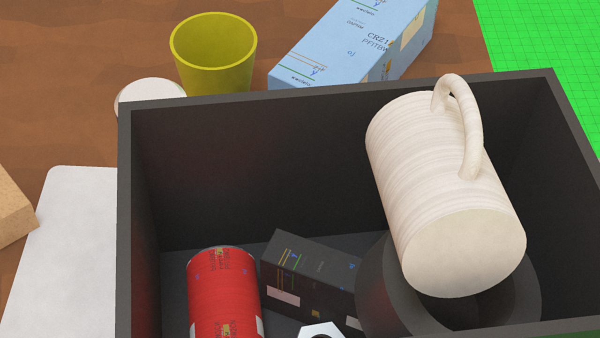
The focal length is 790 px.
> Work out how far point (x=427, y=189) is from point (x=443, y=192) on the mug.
10 mm.
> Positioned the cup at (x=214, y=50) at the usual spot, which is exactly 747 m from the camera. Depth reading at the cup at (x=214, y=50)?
I think there's been a mix-up: it looks like 747 mm, not 747 m.
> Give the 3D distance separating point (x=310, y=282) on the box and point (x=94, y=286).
184 mm.
